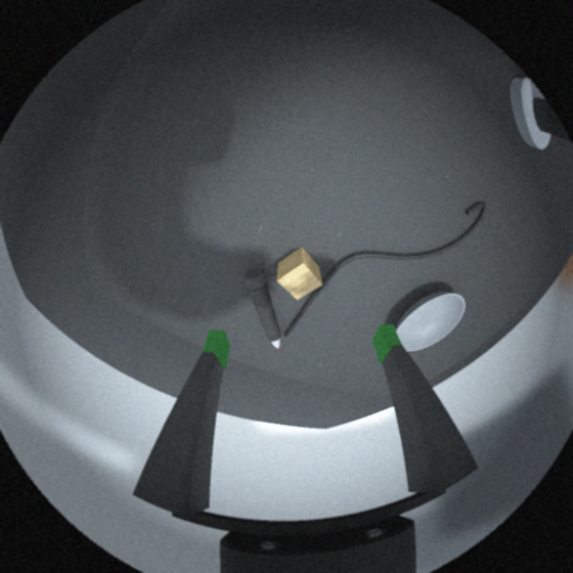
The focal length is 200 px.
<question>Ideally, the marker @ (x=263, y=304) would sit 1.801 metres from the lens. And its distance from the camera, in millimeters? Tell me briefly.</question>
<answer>Relative to the camera, the marker @ (x=263, y=304) sits at a depth of 190 mm.</answer>
